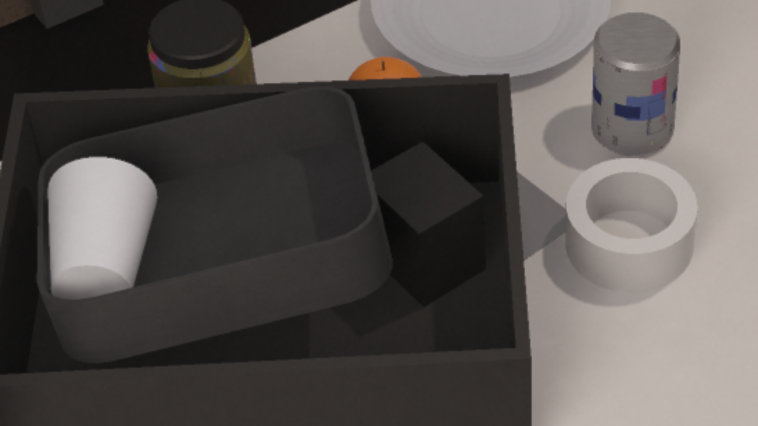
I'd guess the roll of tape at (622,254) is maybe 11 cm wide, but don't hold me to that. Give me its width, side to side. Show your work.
Distance ≈ 153.0 cm
Opposite edges: (565, 225), (694, 225)
Apparent size = 694 − 565 = 129 px
Focal length ≈ 1870 px
True size = distance × apparent size ÷ focal length = 153.0 × 129 ÷ 1870 = 10.6 cm
